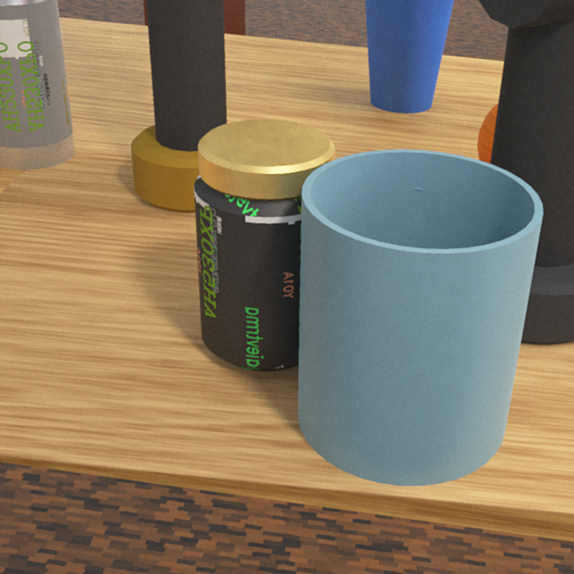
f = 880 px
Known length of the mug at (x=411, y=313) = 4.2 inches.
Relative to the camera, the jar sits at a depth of 11.2 inches.
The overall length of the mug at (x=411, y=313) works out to 4.2 inches.
